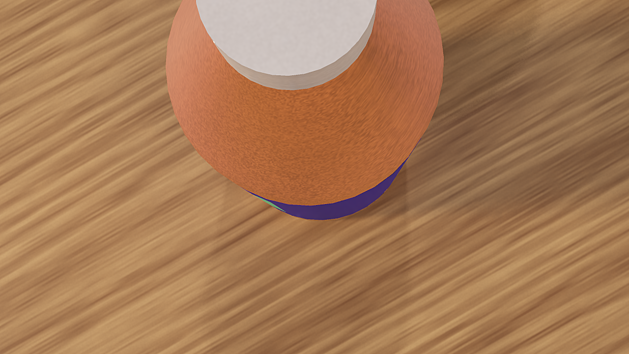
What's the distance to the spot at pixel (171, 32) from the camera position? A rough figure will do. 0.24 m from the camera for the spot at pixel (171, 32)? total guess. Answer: around 0.2 m
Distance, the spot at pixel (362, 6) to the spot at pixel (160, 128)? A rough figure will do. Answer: around 0.21 m
